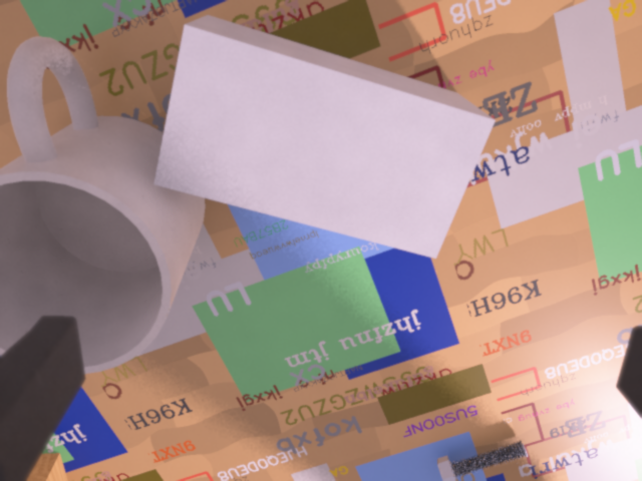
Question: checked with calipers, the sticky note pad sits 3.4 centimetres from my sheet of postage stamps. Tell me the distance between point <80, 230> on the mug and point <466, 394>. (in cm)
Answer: 22.2 centimetres

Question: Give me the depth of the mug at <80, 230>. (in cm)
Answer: 26.6 centimetres

